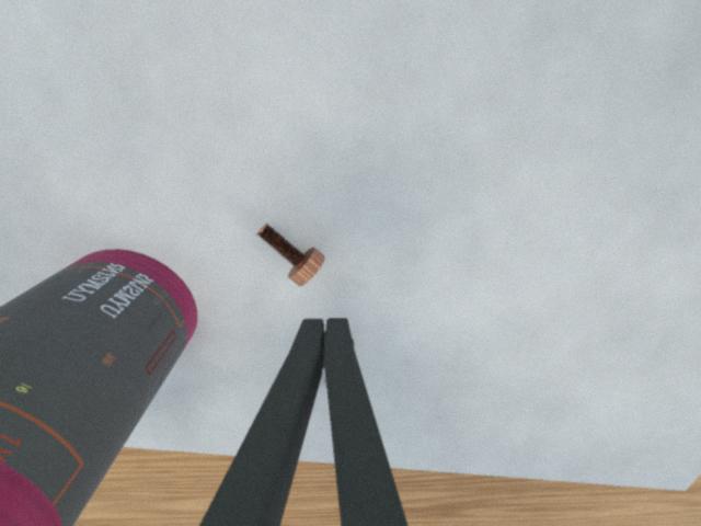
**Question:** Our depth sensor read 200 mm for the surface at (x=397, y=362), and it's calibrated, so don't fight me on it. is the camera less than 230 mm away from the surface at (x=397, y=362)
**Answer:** yes

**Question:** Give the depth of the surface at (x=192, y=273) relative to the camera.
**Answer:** around 172 mm

